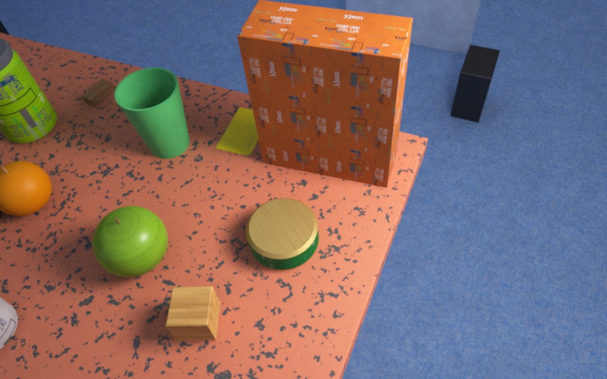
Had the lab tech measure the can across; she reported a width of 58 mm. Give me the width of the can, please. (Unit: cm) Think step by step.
True size = 5.8 cm (from the question)
No estimate is needed, so the answer is 5.8 cm.
